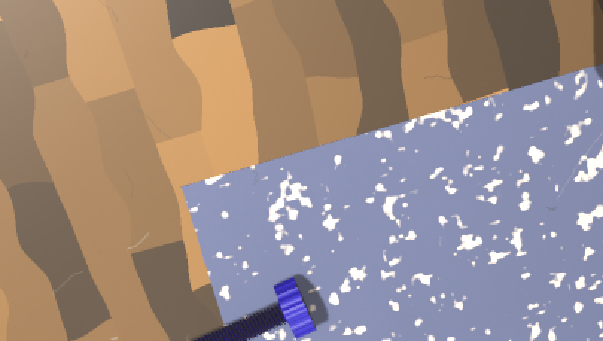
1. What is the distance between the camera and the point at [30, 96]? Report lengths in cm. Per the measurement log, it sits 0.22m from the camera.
22 centimetres
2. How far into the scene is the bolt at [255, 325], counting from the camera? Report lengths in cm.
23.8 centimetres
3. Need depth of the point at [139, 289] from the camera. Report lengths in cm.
24 centimetres
